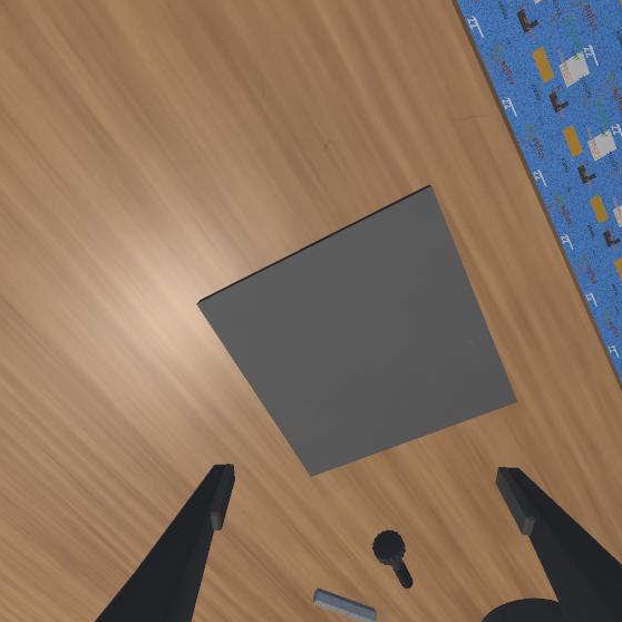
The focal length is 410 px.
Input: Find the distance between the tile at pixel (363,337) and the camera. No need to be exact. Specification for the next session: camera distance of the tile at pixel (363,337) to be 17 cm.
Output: roughly 15 cm
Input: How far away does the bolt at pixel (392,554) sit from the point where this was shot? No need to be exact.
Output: roughly 18 cm
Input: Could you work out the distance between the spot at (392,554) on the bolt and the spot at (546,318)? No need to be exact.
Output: roughly 12 cm
